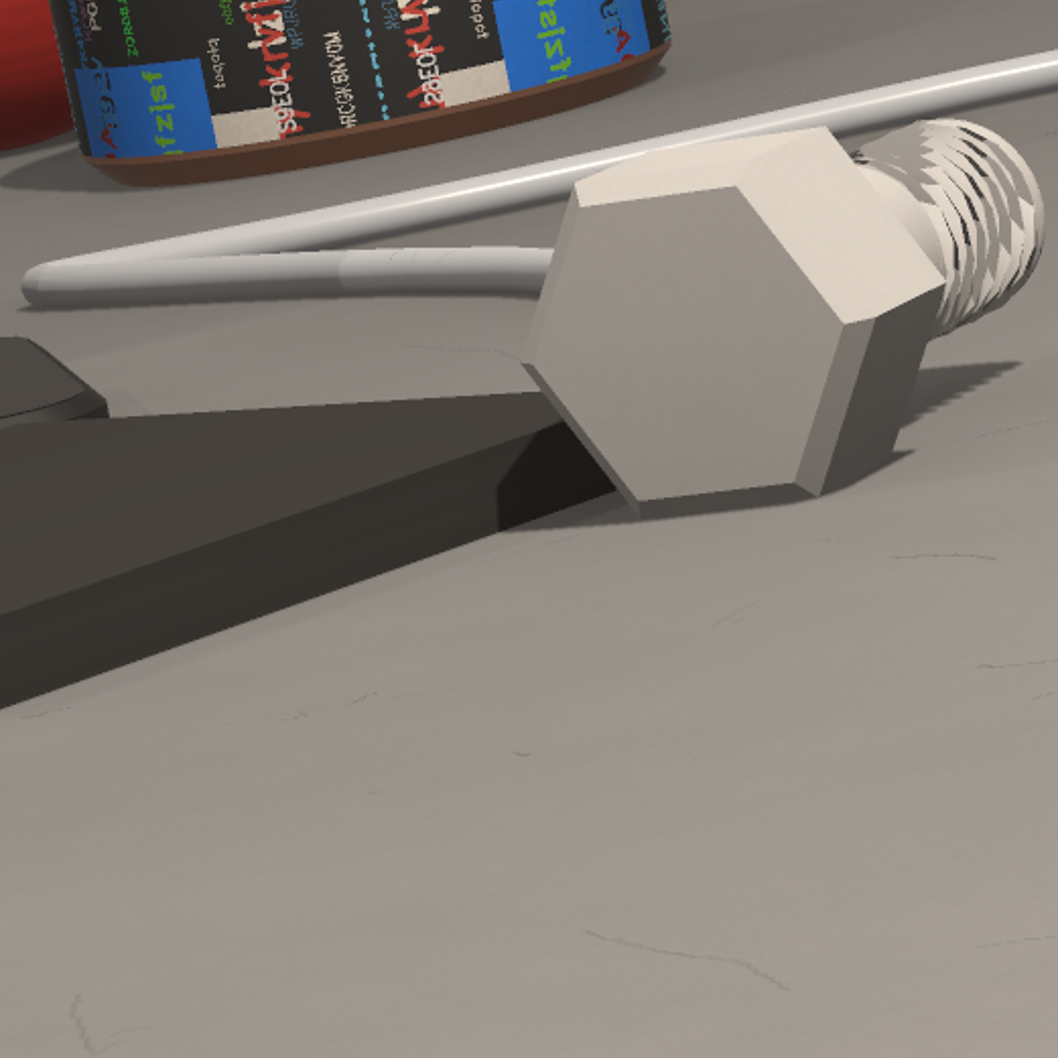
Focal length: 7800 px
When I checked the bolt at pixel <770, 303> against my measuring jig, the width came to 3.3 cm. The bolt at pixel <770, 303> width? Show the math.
Physical span ≈ 3.3 cm (your figure)
No estimate is needed, so the answer is 3.3 cm.
